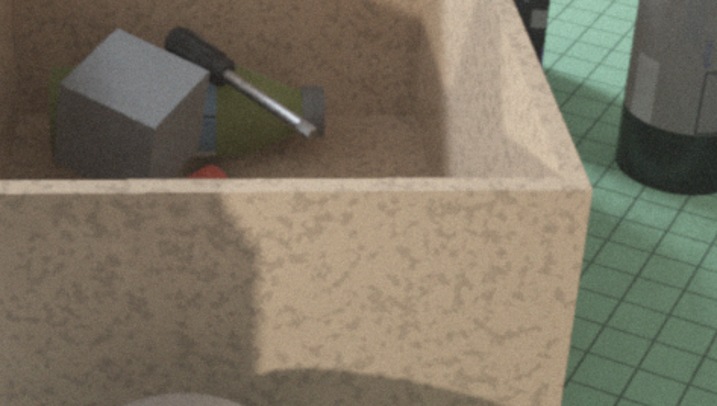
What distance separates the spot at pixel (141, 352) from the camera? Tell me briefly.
It's roughly 59 cm from the lens.
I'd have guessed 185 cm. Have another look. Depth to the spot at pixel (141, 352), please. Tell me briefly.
Approximately 59 cm.
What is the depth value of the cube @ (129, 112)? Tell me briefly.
The camera is 79 cm from the cube @ (129, 112).
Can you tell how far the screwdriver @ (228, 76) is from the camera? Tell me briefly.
That's 86.8 cm.
